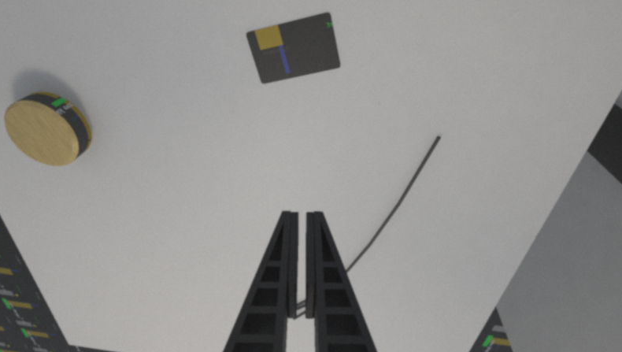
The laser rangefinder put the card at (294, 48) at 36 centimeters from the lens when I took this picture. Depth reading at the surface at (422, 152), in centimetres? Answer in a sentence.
The camera is 41.1 centimeters from the surface at (422, 152).
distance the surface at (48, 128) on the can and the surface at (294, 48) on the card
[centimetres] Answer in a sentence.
It comes to 28.9 centimeters.
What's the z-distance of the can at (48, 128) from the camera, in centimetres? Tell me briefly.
40.2 centimeters.
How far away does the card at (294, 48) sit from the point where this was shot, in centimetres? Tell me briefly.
36 centimeters.
